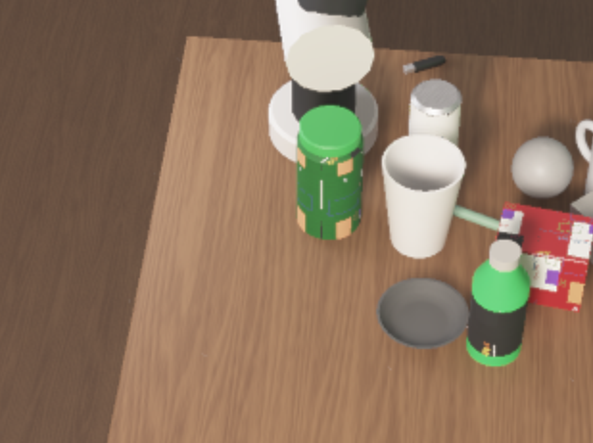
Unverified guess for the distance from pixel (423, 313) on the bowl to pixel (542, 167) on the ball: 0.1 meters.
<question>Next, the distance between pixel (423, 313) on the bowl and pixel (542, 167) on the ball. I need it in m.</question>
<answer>around 0.2 meters</answer>
